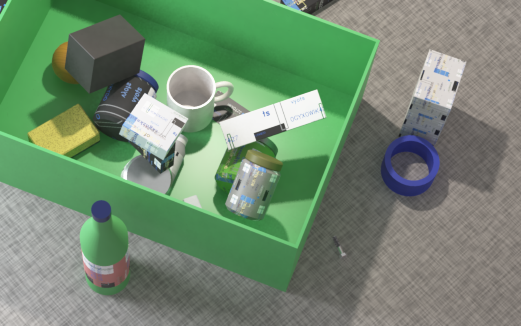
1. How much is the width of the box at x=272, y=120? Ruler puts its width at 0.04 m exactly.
0.04 m.
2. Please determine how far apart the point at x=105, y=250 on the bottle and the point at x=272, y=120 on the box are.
0.31 m.
